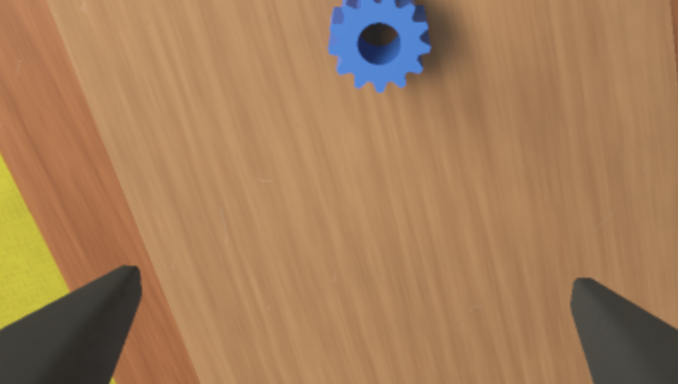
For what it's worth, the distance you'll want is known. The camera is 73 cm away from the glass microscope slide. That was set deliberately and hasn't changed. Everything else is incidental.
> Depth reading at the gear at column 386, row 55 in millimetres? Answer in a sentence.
The camera is separated from the gear at column 386, row 55 by 324 mm.
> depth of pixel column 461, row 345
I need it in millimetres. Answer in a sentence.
The camera is separated from pixel column 461, row 345 by 392 mm.
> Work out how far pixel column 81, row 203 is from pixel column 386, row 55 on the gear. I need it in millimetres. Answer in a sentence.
Pixel column 386, row 55 on the gear and pixel column 81, row 203 are 136 mm apart.
